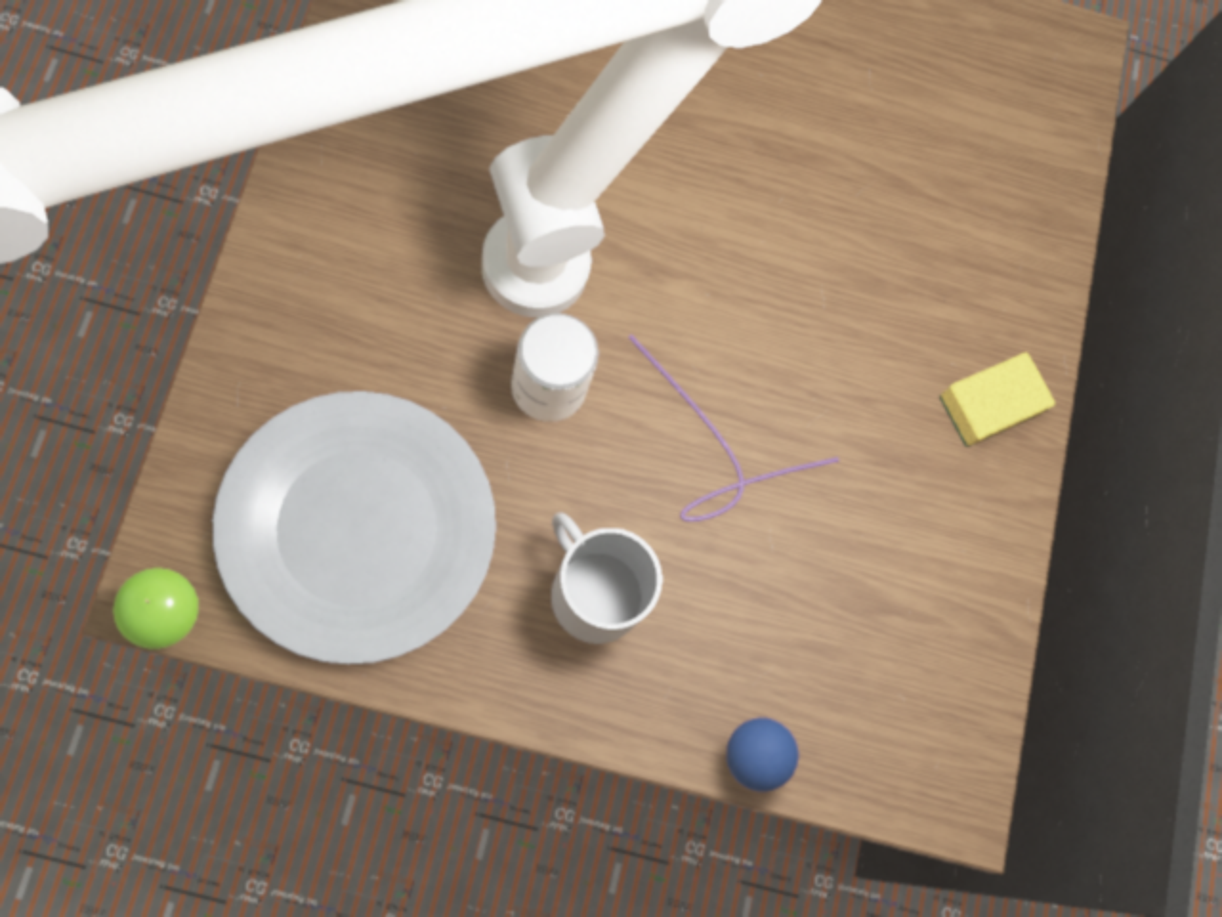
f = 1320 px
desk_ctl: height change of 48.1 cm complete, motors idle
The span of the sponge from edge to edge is 6.4 cm.
